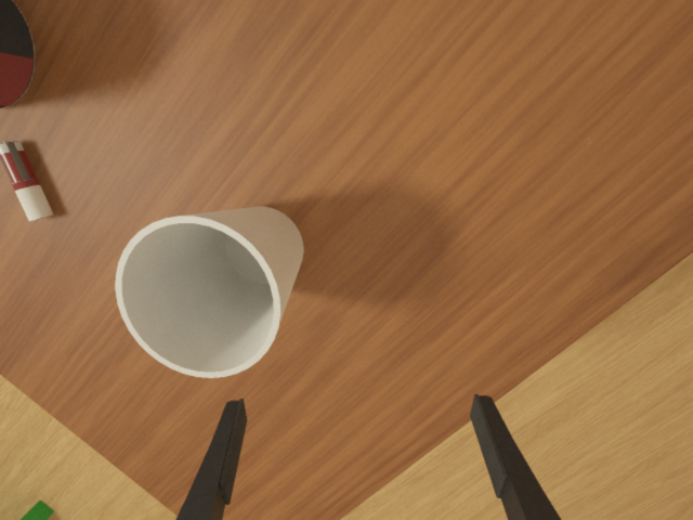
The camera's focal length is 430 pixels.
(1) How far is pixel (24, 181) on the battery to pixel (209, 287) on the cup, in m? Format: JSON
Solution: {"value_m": 0.144}
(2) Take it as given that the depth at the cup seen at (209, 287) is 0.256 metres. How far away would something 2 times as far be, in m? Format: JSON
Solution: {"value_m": 0.512}
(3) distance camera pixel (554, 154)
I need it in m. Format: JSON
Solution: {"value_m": 0.243}
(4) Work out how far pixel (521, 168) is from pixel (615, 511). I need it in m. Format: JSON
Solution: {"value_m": 1.298}
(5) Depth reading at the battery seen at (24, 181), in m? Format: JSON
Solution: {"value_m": 0.277}
